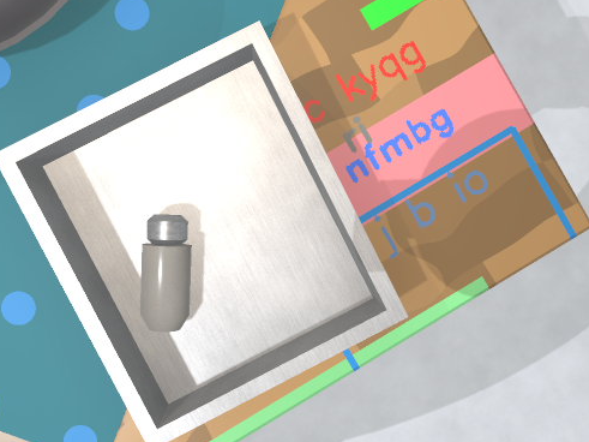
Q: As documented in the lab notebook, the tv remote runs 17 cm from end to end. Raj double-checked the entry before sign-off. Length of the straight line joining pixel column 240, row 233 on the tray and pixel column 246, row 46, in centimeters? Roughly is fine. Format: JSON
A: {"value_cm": 9}
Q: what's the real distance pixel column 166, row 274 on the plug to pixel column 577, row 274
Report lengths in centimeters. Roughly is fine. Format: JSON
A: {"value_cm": 88}
